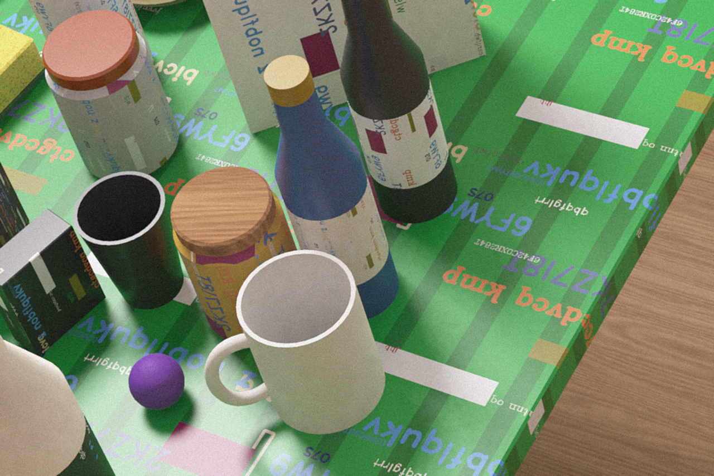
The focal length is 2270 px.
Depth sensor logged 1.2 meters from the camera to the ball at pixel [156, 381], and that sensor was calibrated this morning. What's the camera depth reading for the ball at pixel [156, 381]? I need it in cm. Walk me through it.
Distance from the camera = 120.0 cm (as stated)
Answer: 120.0 cm
